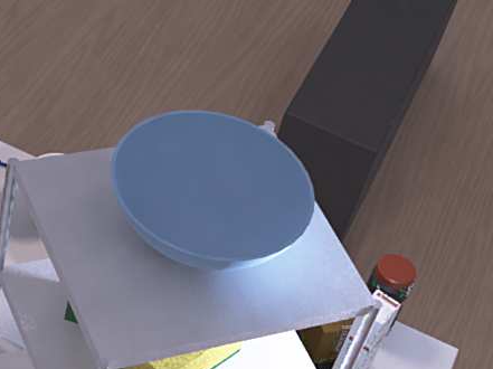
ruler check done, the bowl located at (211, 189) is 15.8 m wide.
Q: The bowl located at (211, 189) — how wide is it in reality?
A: I think there's been a mix-up: it looks like 15.8 cm, not 15.8 m.
